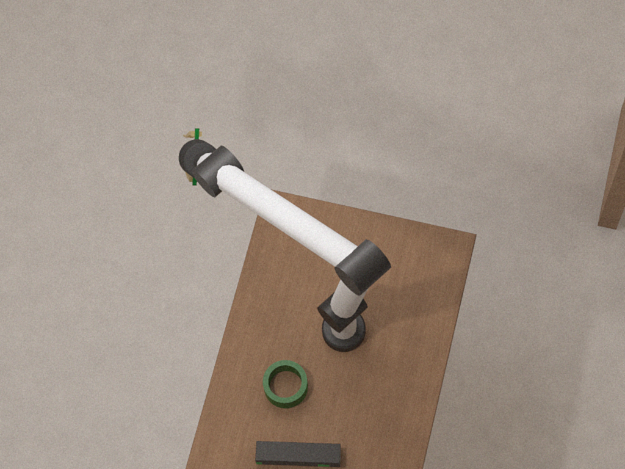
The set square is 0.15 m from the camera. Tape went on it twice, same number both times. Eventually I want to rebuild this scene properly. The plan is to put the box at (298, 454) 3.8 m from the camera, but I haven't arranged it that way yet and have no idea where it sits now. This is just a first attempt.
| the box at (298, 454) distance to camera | 3.58 m |
